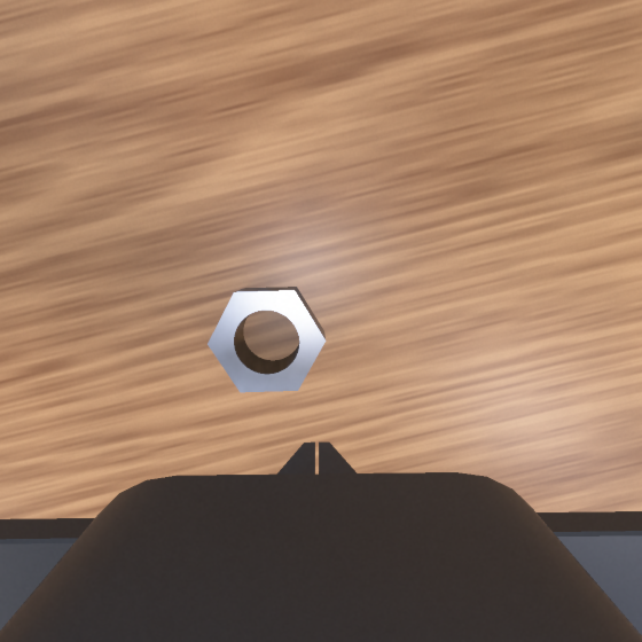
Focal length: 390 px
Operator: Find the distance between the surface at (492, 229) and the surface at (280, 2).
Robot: ~4.7in
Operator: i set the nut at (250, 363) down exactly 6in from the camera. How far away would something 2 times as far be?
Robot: 12in
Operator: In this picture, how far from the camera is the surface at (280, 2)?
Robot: ~5.7in
